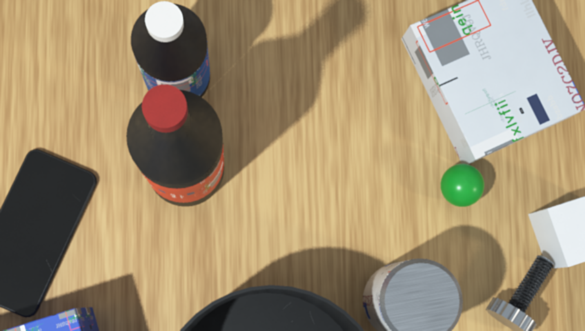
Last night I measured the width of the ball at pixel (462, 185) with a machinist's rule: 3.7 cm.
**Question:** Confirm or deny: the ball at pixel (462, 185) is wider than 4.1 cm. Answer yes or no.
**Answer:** No

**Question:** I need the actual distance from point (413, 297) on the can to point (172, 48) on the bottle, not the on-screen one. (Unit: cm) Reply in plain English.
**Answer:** Straight line: 26.4 cm.

